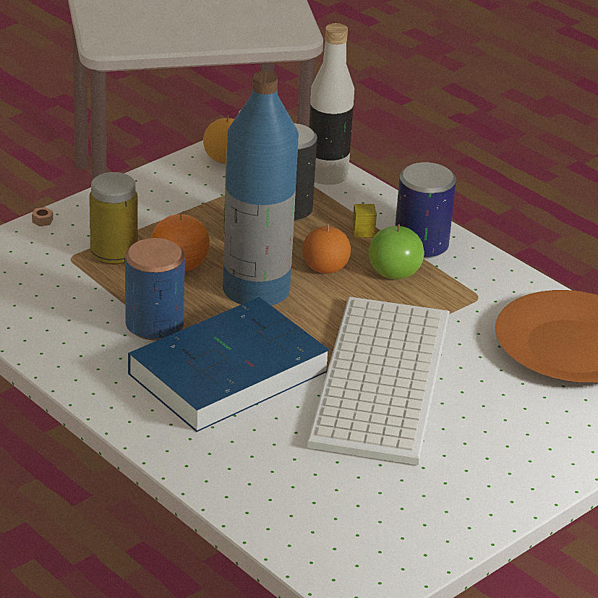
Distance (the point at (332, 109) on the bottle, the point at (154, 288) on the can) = 0.45 m
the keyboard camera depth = 2.35 m
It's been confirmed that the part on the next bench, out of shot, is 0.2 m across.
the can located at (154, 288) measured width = 0.07 m
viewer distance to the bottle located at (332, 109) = 2.68 m
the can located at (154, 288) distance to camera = 2.39 m
